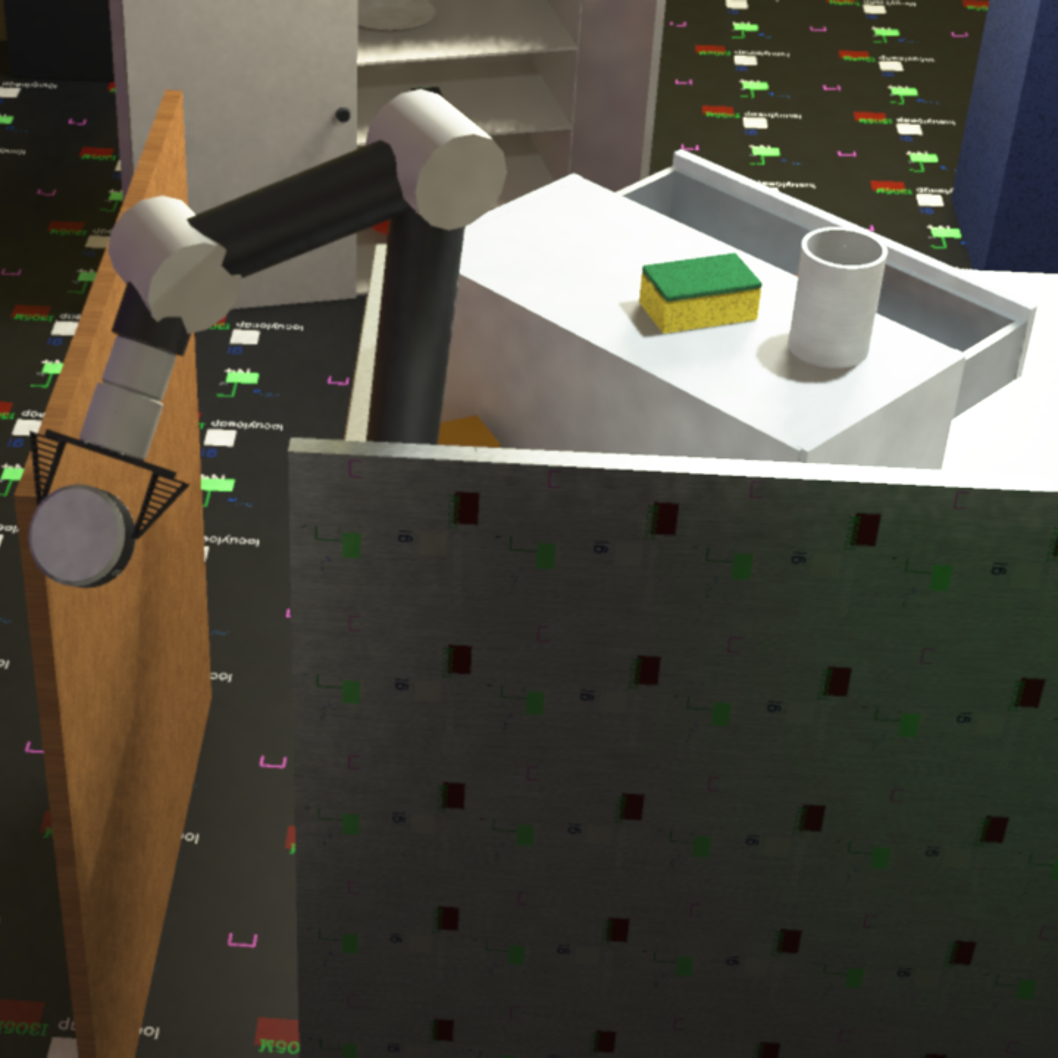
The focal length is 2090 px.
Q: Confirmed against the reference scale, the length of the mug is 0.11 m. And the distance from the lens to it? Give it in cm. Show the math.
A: Actual size ~ 11.0 cm, as given
Edge pixels: (823, 367), (848, 228)
Apparent size = sqrt((848 - 823)**2 + (367 - 228)**2) = 141 px
Distance = focal length * actual size / apparent size = 2090 * 11.0 / 141 = 163.0 cm
